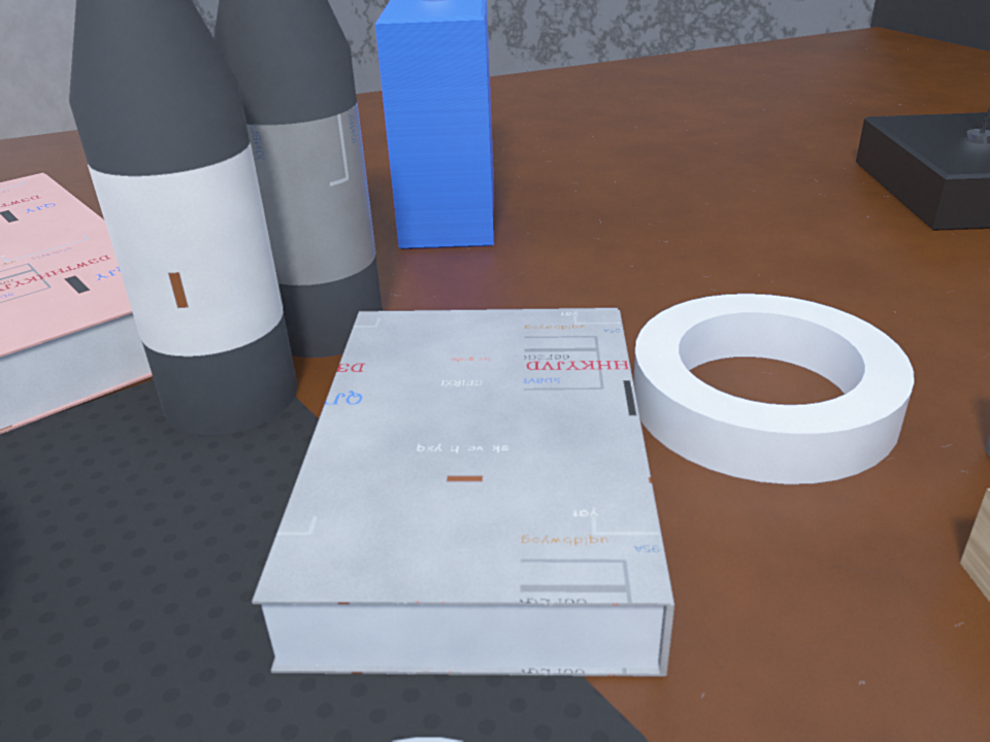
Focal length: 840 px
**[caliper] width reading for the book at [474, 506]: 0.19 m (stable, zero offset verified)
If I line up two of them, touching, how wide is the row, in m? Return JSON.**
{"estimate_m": 0.38}

